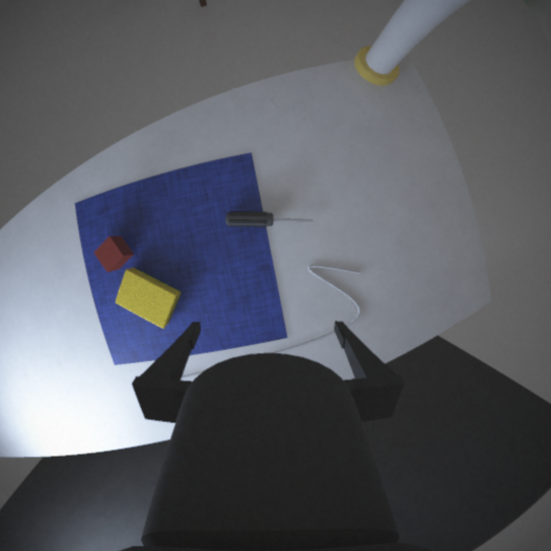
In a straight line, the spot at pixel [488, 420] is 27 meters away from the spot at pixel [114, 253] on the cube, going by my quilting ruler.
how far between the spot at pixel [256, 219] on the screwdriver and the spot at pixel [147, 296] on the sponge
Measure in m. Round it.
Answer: 0.22 meters
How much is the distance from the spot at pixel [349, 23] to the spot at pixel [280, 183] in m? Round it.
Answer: 1.73 meters
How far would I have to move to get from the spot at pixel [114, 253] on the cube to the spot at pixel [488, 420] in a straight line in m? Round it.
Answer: I think there's been a mix-up: it looks like 0.81 meters, not 27 meters.
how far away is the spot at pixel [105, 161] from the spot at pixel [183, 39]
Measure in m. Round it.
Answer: 1.46 meters
